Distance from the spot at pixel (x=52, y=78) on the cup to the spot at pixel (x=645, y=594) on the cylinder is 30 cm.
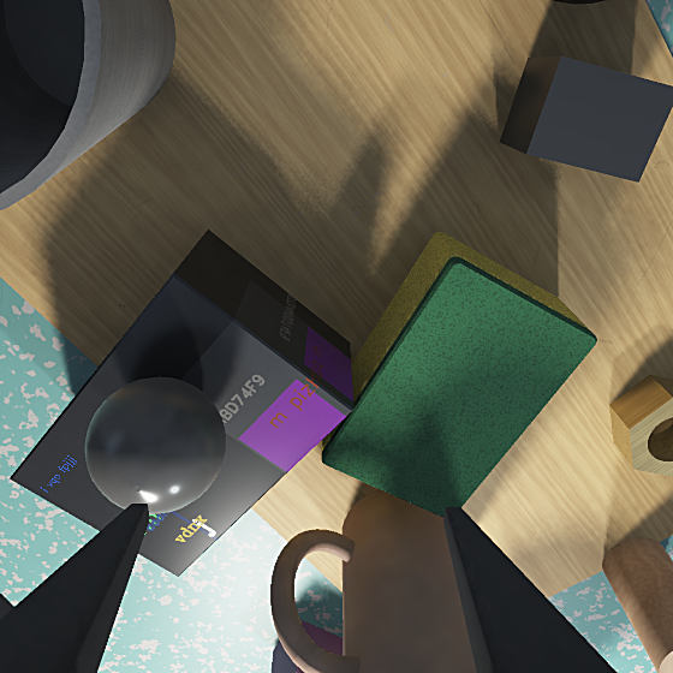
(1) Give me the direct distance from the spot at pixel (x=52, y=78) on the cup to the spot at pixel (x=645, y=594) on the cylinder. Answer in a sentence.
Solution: The direct distance between the spot at pixel (x=52, y=78) on the cup and the spot at pixel (x=645, y=594) on the cylinder works out to 30 cm.
